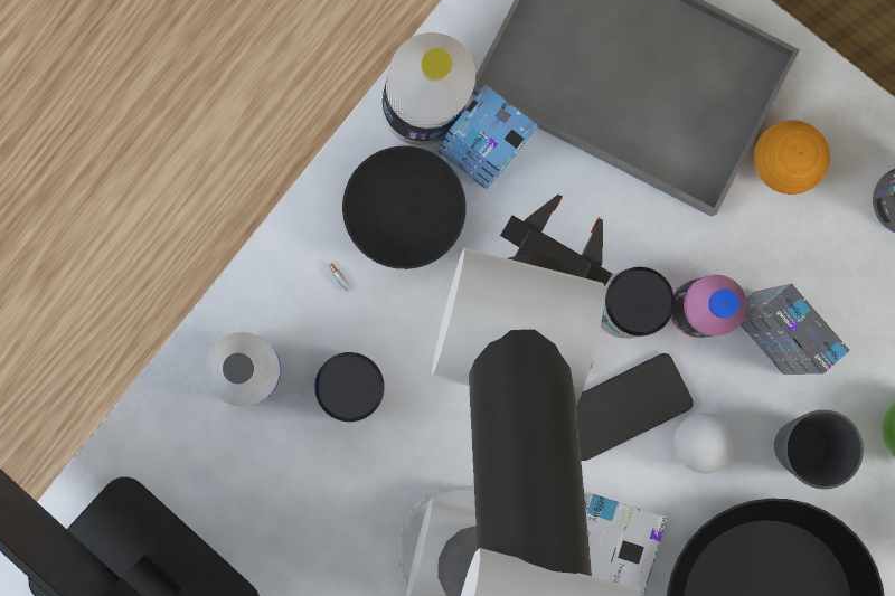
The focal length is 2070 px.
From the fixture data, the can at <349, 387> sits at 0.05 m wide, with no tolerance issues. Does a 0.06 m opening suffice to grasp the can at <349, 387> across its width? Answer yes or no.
yes
